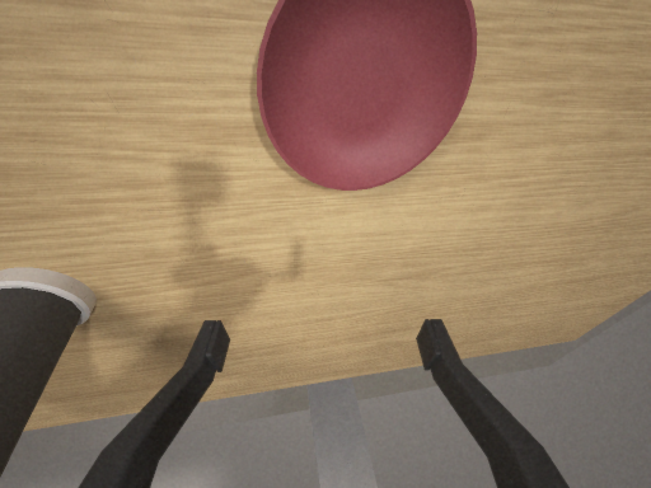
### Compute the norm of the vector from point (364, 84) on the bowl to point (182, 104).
134 millimetres

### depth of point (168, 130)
203 millimetres

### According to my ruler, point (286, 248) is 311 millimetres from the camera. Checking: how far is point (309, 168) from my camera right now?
222 millimetres

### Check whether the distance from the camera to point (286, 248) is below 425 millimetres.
yes

